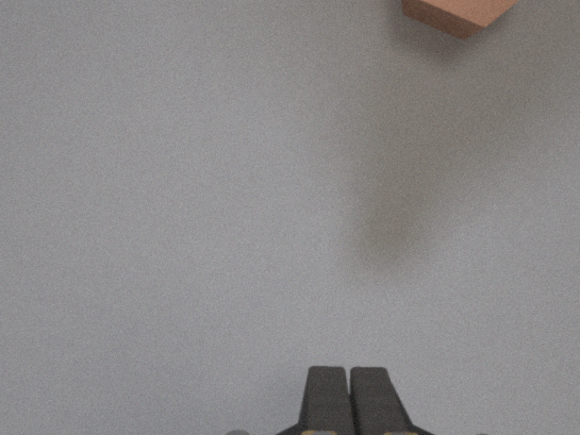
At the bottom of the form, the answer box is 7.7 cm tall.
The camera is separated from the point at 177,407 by 16.1 cm.
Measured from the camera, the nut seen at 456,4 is 12.6 cm away.
